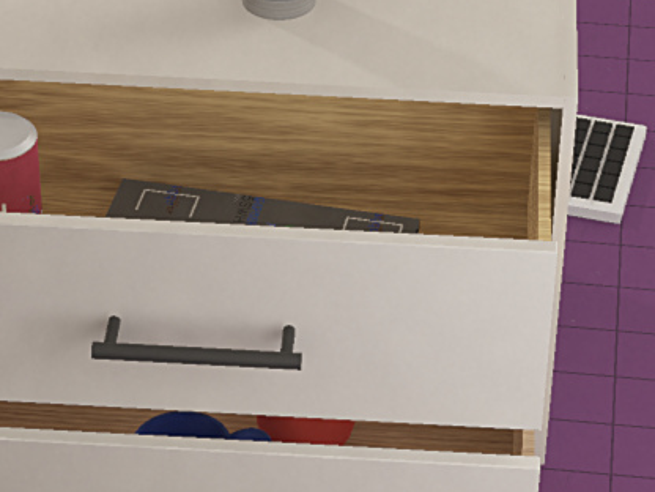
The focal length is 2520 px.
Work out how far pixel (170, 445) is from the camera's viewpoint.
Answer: ~1.64 m
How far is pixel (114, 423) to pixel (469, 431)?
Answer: ~0.26 m
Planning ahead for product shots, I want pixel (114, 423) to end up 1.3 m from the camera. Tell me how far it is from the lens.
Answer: ~1.87 m
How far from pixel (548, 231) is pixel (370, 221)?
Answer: ~0.21 m
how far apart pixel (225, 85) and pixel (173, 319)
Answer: ~0.17 m
